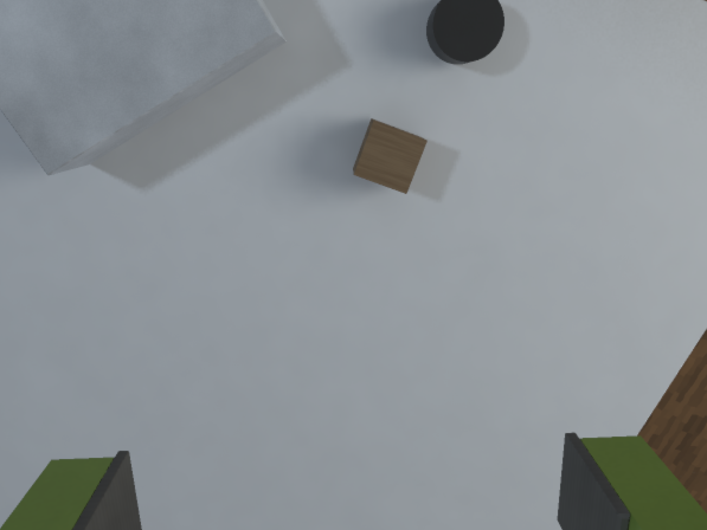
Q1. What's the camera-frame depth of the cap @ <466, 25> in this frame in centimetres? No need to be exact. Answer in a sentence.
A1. It's 36 cm away.

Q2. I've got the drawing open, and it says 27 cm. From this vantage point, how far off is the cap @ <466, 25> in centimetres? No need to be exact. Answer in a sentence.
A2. The stated value is 27 cm.

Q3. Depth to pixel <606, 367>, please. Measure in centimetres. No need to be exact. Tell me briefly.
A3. 34 cm from the camera.

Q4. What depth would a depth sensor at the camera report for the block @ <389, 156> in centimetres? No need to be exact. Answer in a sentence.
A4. The depth is 28 cm.

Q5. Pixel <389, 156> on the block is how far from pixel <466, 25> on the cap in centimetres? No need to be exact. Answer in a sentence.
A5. It comes to 7 cm.

